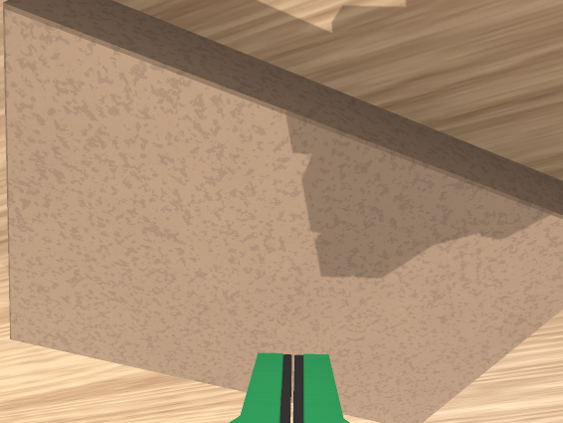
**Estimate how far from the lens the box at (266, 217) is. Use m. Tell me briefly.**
Looks like 0.132 metres.

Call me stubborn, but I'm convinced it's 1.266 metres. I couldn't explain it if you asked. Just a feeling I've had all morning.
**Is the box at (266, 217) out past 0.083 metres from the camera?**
yes

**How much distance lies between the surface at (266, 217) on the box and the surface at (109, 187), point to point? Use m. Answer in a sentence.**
It's about 0.044 metres.

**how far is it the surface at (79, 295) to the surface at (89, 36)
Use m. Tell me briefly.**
~0.091 metres

